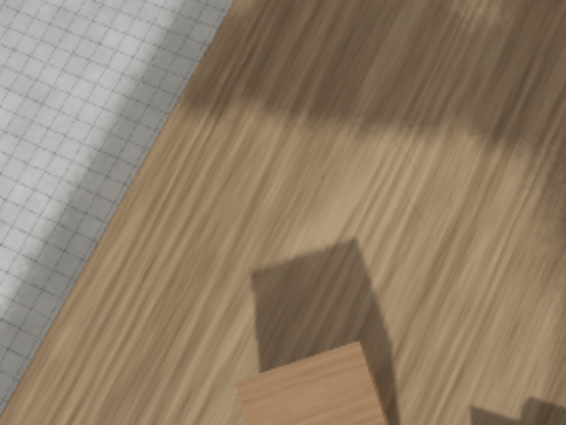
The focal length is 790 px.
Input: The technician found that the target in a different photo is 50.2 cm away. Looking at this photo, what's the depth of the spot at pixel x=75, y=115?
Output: 106.6 cm
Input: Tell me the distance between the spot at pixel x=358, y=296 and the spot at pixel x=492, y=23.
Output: 12.6 cm
